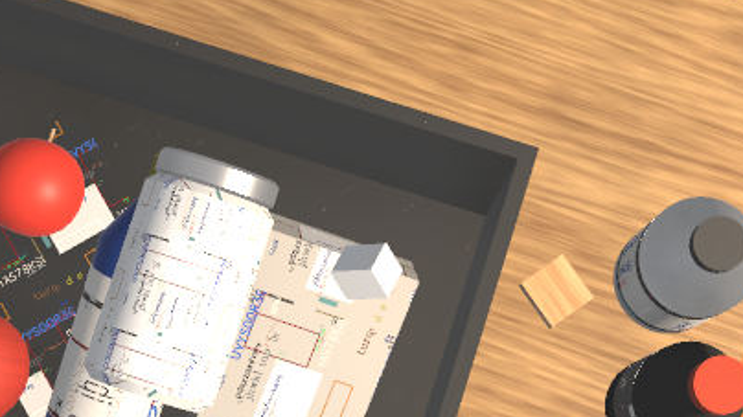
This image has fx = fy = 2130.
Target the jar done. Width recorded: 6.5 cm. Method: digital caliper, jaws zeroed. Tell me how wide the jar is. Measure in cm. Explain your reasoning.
True span = 6.5 cm (given)
There's nothing to calculate: the width is 6.5 cm.
